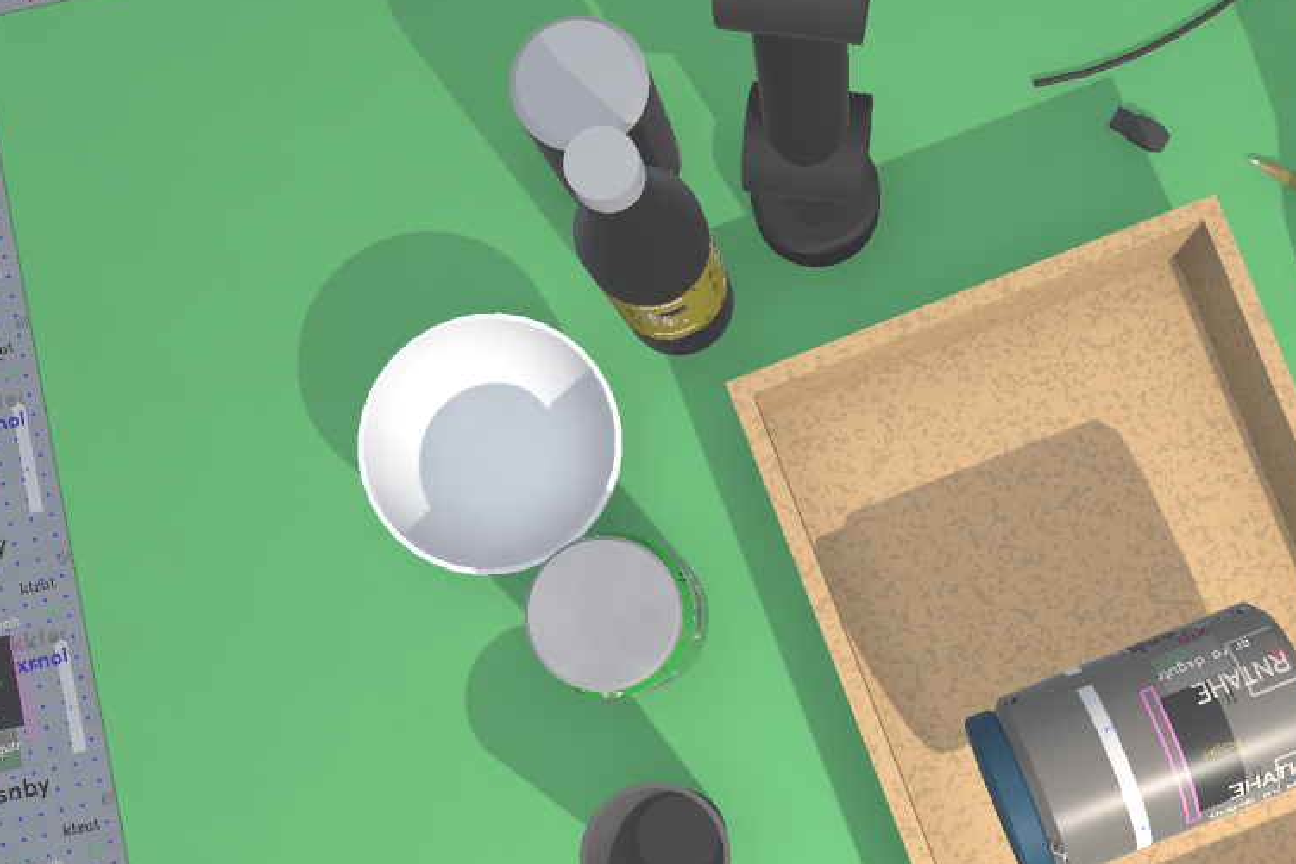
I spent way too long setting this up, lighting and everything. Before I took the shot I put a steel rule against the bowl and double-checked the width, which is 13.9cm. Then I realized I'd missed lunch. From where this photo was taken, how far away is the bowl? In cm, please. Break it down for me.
True size = 13.9 cm (given)
Endpoints: (358, 444), (620, 444)
Size in pixels = 620 − 358 = 262 px
Focal length ≈ 1530 px
Distance = focal length × true size ÷ size in pixels = 1530 × 13.9 ÷ 262 = 81.2 cm
